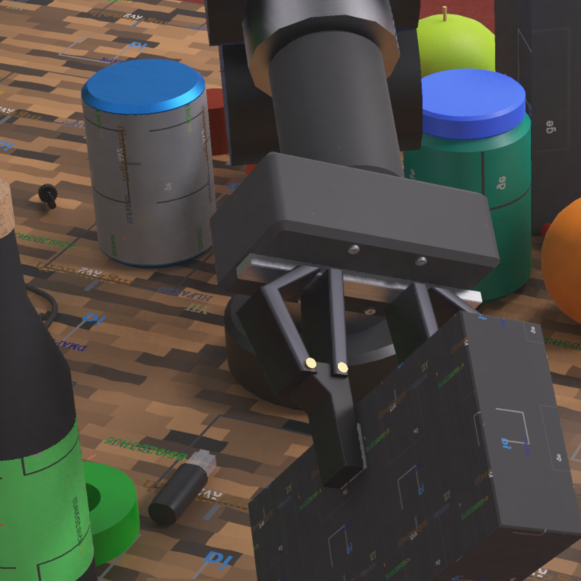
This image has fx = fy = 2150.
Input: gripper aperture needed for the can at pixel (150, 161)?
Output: 73 mm
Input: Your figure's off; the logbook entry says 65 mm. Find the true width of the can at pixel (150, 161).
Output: 65 mm
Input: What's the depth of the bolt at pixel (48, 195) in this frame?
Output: 1238 mm
